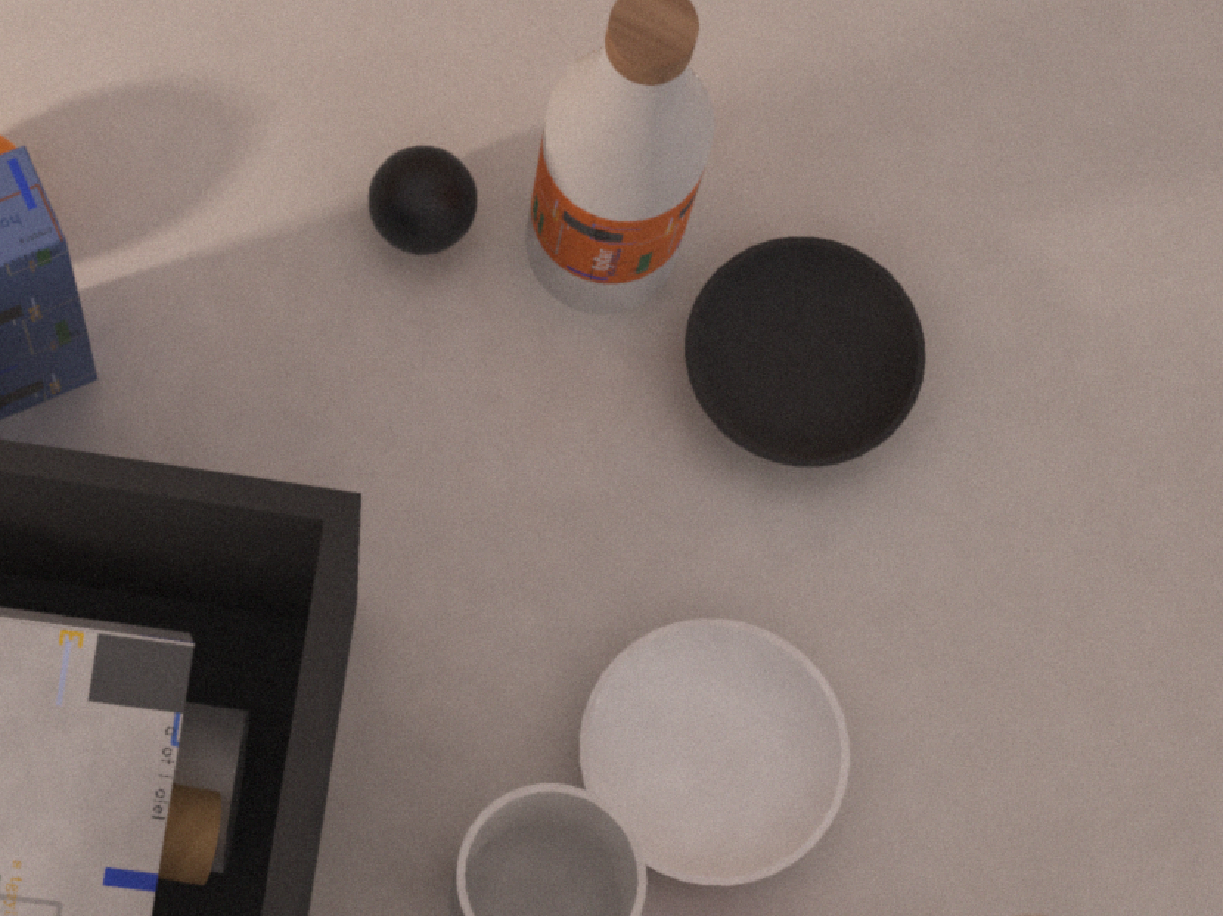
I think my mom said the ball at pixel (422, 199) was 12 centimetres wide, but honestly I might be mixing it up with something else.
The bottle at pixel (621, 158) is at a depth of 123 centimetres.
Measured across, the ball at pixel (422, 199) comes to 4 centimetres.
